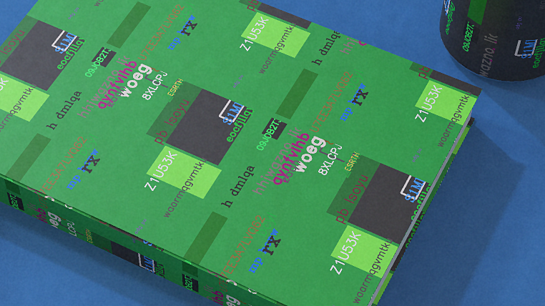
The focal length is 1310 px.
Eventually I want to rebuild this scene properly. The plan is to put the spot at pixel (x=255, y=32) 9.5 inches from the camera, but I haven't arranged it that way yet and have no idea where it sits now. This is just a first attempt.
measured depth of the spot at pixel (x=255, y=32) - 25.2 inches.
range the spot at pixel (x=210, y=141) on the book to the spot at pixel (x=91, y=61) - 3 inches.
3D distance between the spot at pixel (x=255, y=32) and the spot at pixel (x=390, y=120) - 3.2 inches.
